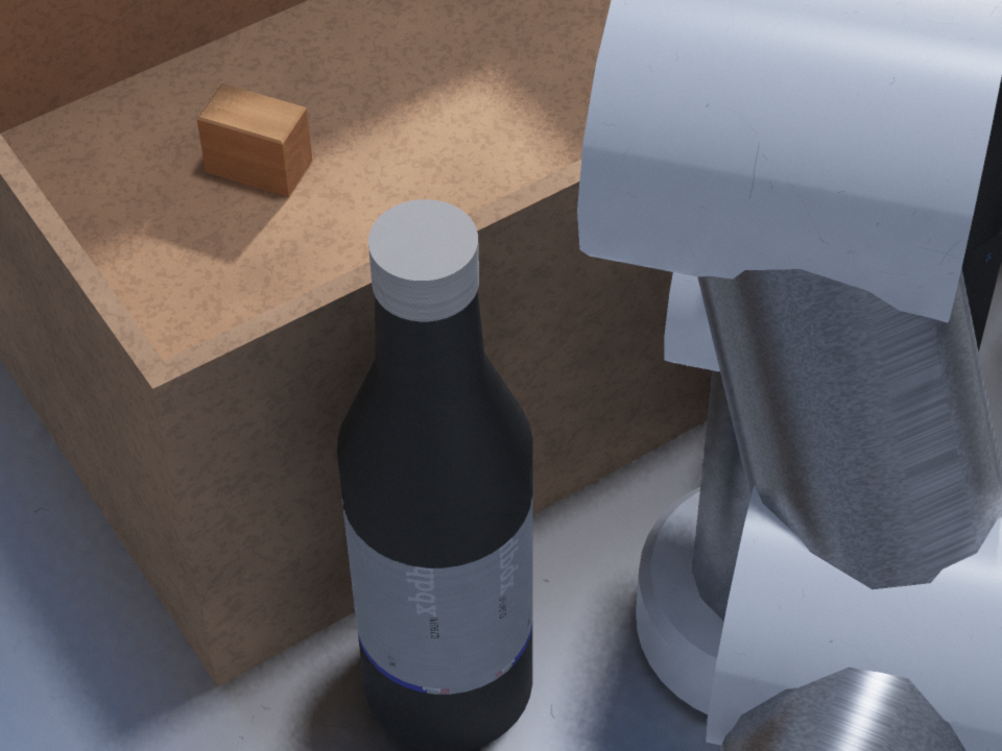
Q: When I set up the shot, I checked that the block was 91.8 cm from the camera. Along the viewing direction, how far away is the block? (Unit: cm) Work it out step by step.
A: Depth = 91.8 cm (from the question)
So the depth is 91.8 cm.
